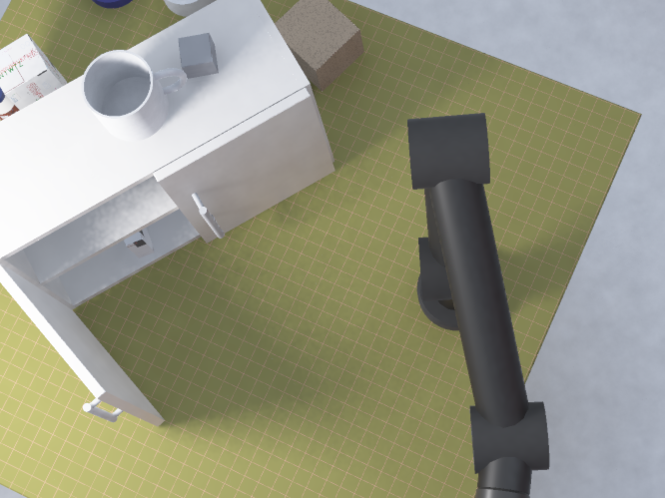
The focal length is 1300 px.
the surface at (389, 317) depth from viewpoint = 194 cm.
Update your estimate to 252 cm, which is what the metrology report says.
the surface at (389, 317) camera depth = 252 cm.
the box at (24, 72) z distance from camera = 245 cm.
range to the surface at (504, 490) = 216 cm.
